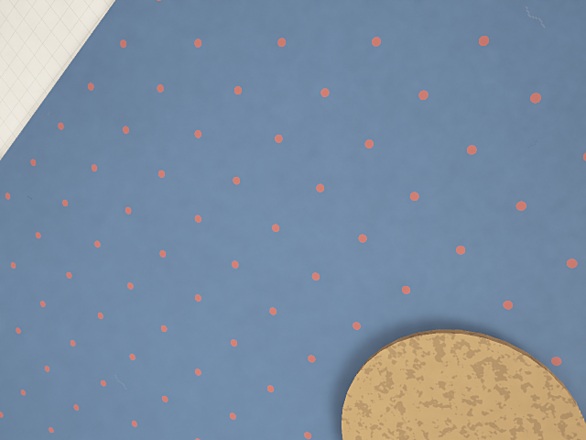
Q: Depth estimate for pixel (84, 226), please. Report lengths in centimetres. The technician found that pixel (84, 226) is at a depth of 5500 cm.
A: That 5500 cm doesn't fit this picture. I'd estimate 26.1 cm.
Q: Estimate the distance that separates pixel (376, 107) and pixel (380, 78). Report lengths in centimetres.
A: Somewhere around 1.1 cm.
